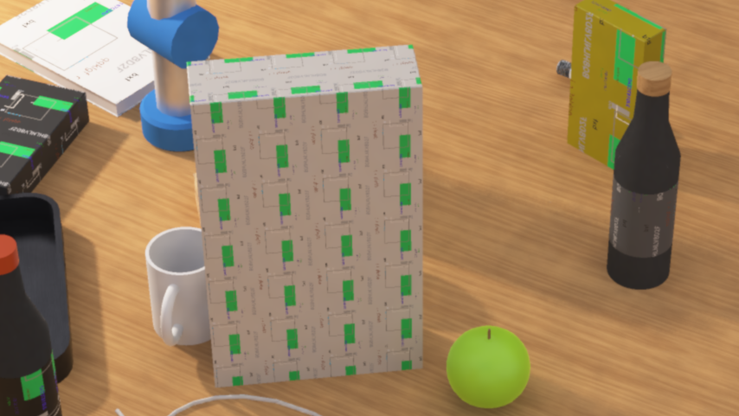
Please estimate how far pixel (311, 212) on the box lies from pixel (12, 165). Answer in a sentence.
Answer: Pixel (311, 212) on the box and pixel (12, 165) are 44 centimetres apart.
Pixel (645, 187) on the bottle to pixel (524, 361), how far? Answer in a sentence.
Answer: The segment joining pixel (645, 187) on the bottle and pixel (524, 361) has a length of 20 centimetres.
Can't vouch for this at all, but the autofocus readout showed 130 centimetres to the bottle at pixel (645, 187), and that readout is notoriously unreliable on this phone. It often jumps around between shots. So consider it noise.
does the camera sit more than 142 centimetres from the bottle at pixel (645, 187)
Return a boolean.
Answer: true
